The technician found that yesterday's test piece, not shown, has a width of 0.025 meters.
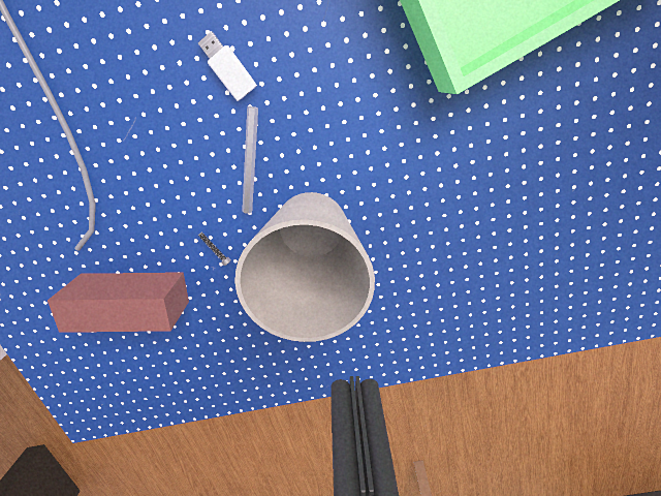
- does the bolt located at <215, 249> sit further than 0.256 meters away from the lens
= Yes
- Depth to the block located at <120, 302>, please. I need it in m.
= 0.292
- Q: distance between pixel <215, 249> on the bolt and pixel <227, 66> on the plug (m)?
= 0.14
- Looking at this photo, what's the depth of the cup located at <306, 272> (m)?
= 0.301
